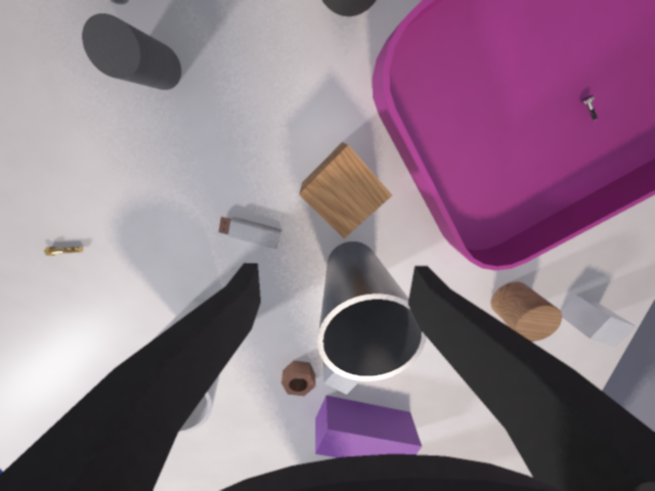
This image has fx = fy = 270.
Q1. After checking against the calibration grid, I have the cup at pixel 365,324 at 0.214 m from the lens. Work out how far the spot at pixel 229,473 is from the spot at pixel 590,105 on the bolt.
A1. 0.555 m

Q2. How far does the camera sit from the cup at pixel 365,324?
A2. 0.214 m

